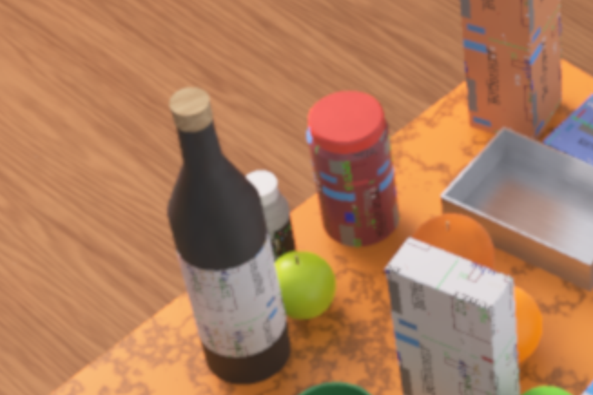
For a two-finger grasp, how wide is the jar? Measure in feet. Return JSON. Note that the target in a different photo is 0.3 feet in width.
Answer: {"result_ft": 0.2}
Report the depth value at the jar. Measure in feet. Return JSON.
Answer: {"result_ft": 5.3}
